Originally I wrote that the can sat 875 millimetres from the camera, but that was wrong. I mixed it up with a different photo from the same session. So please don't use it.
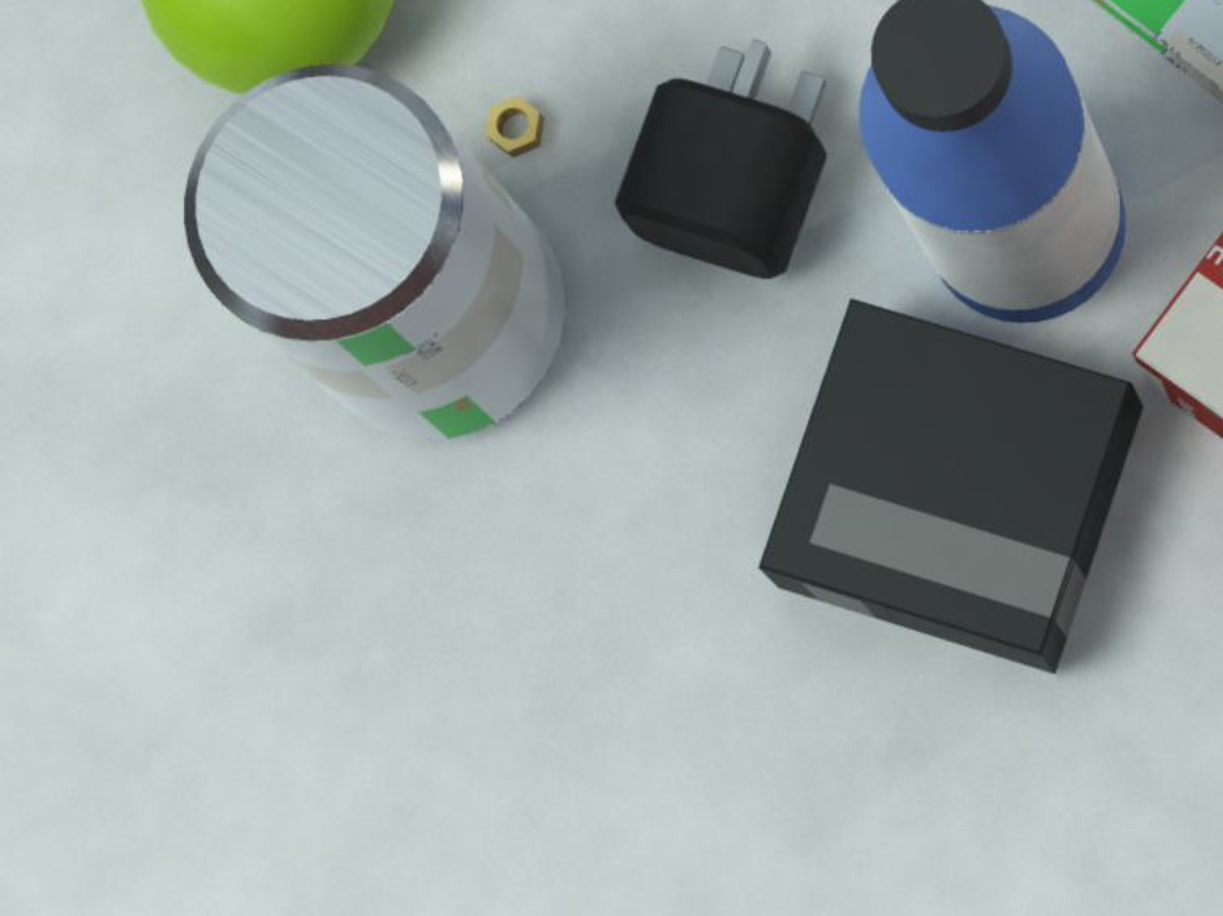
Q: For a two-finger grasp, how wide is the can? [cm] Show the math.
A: Distance from the camera ≈ 117.6 cm
Edges: (273, 346), (478, 162)
Span in the image = sqrt((478 - 273)^2 + (346 - 162)^2) = 275 px
Focal length ≈ 5090 px
Physical span = distance from the camera * span in the image / focal length = 117.6 * 275 / 5090 = 6.4 cm
